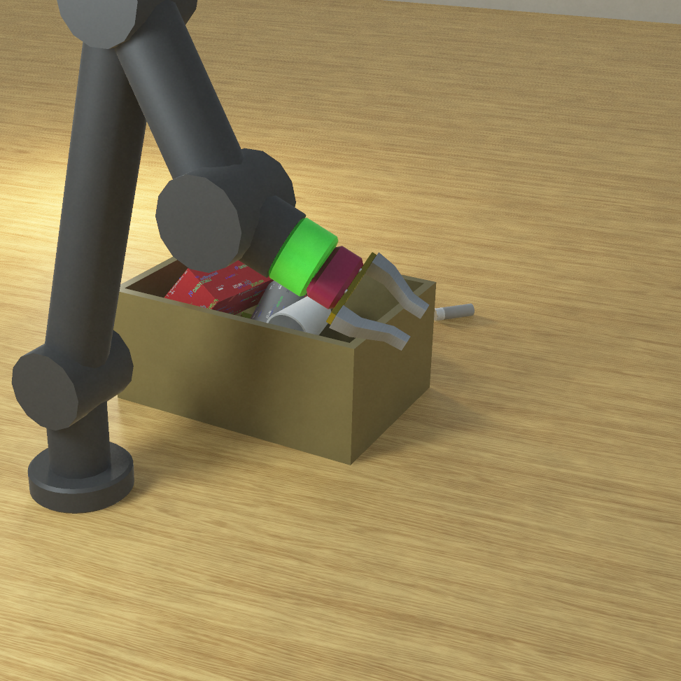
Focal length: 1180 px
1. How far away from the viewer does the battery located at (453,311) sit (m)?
Approx. 1.99 m.
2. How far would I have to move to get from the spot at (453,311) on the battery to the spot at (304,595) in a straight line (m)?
Approx. 0.79 m.
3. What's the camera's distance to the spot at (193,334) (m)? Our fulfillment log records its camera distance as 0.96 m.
0.96 m.
